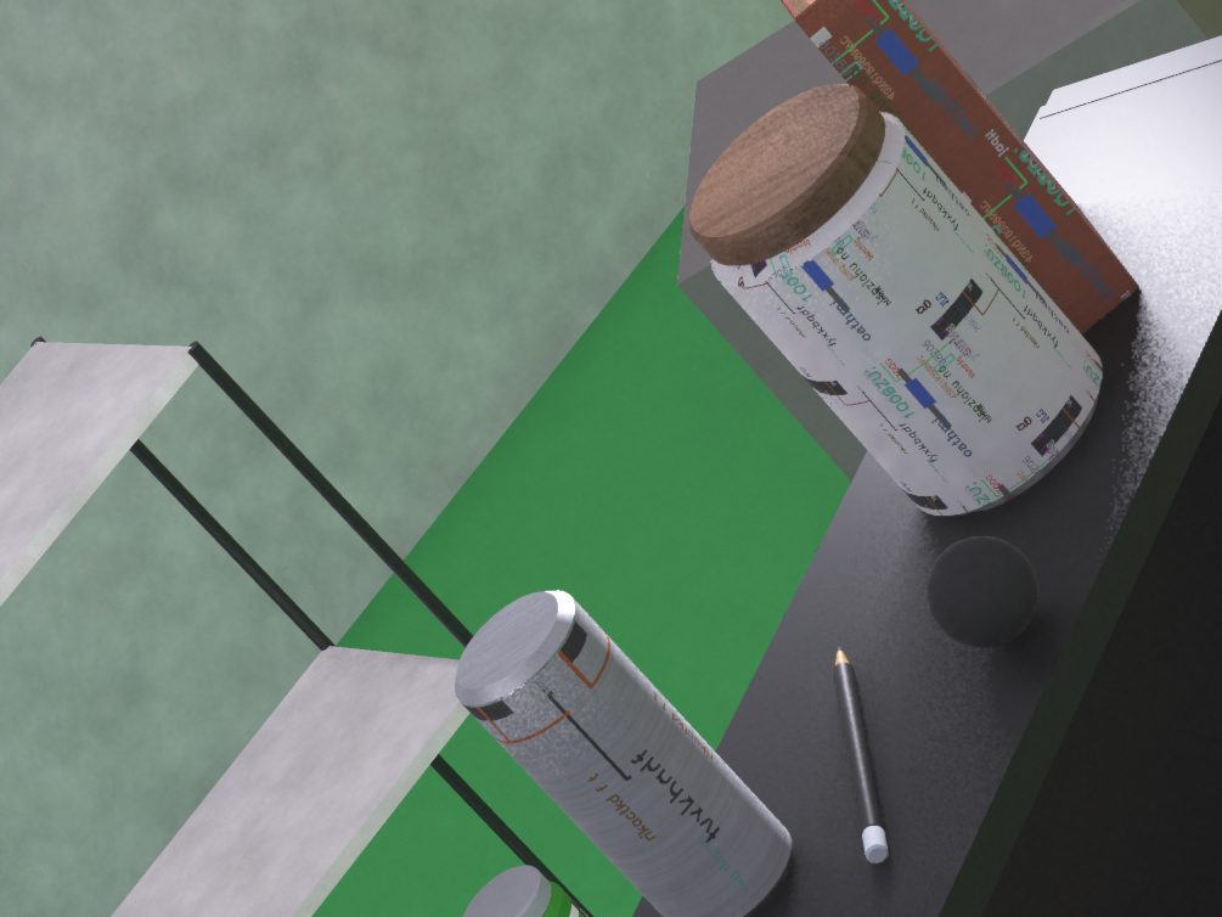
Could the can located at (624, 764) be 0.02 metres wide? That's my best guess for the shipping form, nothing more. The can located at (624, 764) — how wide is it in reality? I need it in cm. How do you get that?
Distance from the camera ≈ 220.3 cm
Opposite edges: (569, 817), (678, 714)
Span in the image = √((678 - 569)² + (817 - 714)²) = 150 px
Focal length ≈ 6320 px
True span = distance from the camera · span in the image / focal length = 220.3 · 150 / 6320 = 5.2 cm
